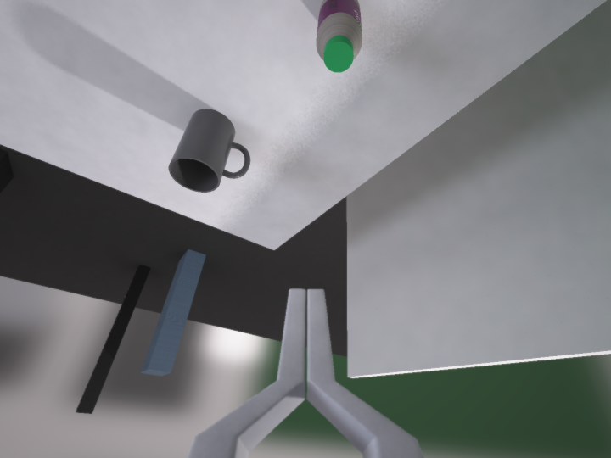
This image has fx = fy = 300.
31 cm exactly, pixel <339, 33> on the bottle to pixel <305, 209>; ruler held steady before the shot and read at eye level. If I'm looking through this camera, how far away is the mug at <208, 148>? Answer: approximately 32.4 cm
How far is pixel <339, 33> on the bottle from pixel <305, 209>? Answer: 31 cm
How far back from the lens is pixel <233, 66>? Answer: approximately 31.1 cm
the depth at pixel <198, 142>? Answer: approximately 32.3 cm
